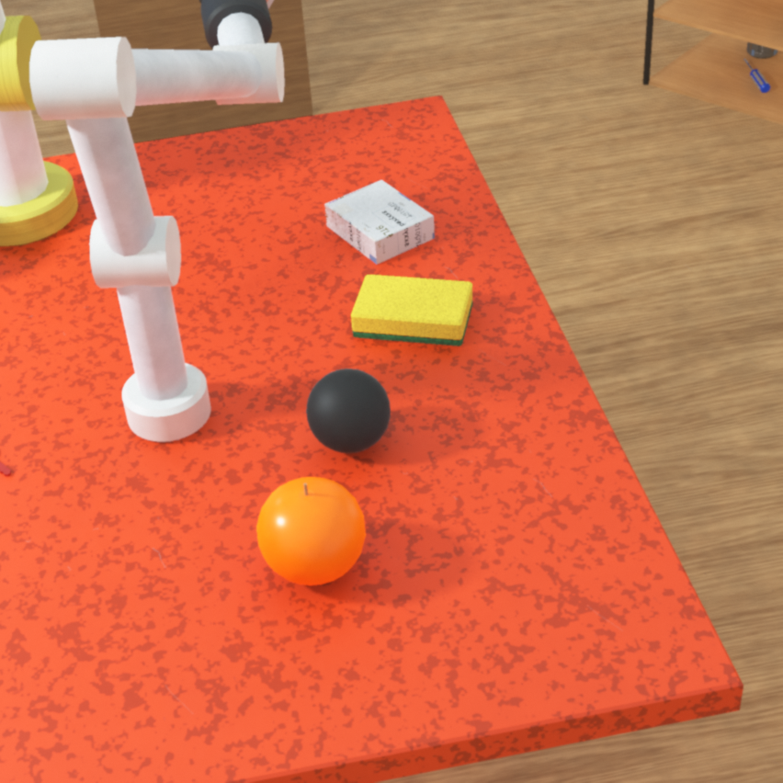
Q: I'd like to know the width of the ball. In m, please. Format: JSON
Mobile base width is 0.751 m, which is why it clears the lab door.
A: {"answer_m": 0.065}
